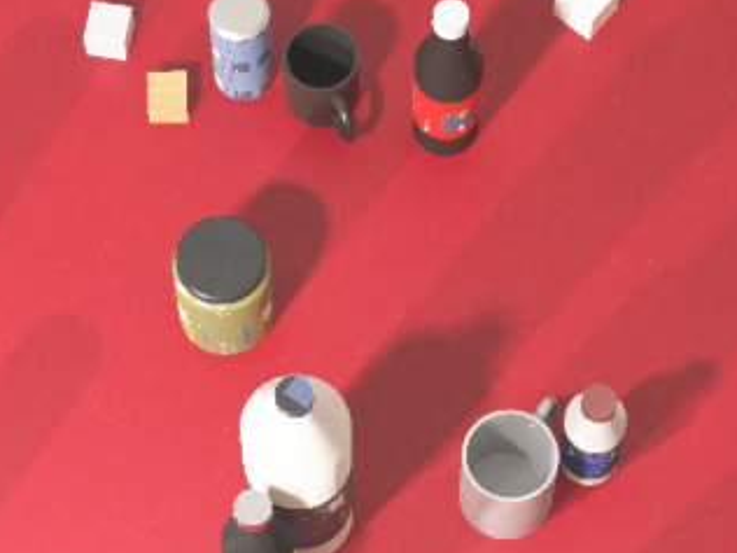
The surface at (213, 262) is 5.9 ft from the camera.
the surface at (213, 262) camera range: 5.9 ft.
